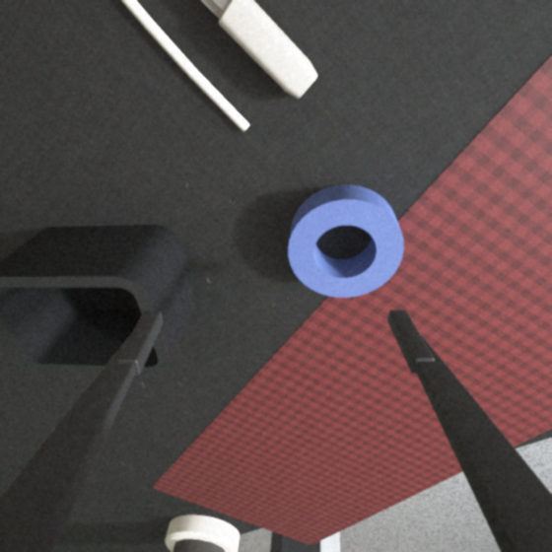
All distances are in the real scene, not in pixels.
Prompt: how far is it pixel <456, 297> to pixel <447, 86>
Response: Approximately 0.12 meters

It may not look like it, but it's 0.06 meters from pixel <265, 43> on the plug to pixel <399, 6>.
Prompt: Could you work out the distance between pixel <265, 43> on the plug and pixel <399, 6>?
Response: 0.06 meters

